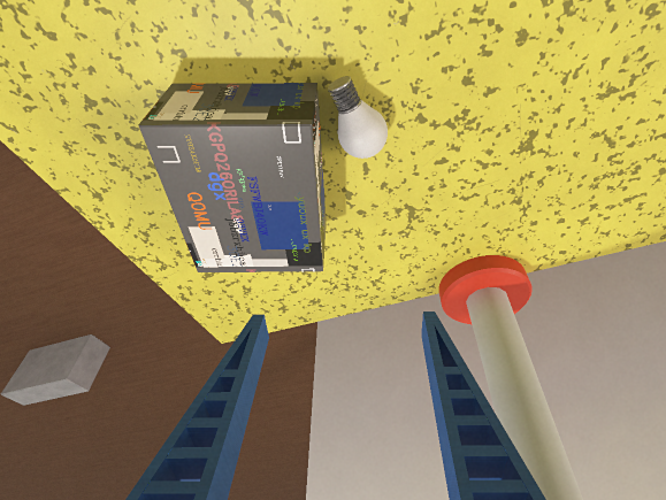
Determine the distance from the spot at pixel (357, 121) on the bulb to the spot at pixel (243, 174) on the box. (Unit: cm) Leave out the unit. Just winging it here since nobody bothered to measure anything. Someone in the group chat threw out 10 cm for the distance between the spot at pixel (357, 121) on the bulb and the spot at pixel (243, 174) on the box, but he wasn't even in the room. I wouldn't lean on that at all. 8
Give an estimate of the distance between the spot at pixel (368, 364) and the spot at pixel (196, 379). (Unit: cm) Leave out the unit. 175
